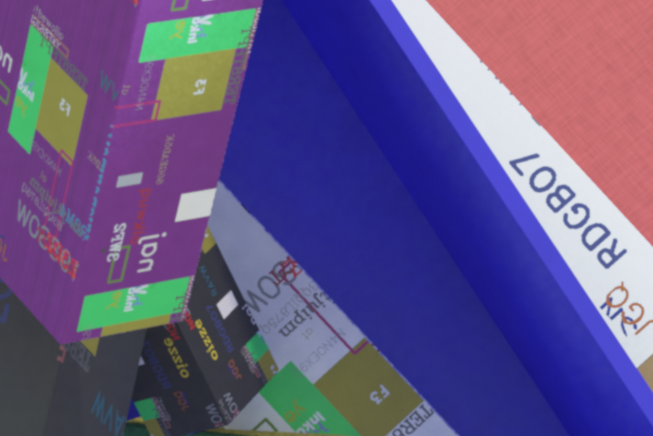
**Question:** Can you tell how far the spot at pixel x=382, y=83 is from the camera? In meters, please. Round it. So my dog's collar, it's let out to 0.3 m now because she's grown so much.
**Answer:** 1.6 m.

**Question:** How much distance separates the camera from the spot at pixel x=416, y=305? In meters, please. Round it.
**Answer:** 1.7 m.

